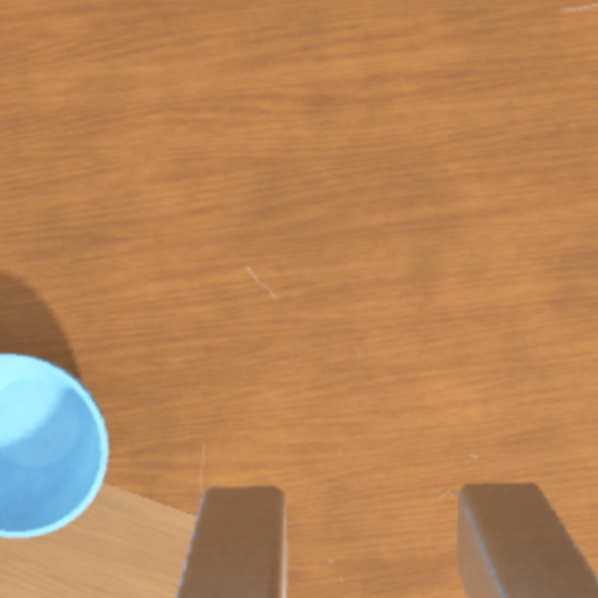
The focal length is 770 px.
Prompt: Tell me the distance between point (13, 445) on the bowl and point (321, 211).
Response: 209 mm.

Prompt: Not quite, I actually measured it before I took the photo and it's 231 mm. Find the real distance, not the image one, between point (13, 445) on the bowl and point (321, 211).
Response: 231 mm.

